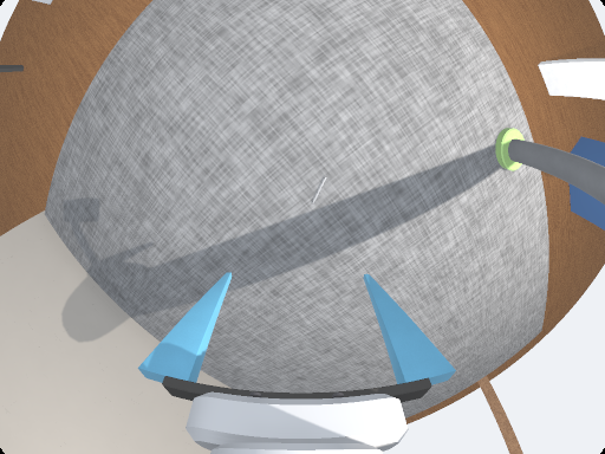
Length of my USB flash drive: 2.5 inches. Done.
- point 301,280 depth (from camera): 18.1 inches
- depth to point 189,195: 15.4 inches
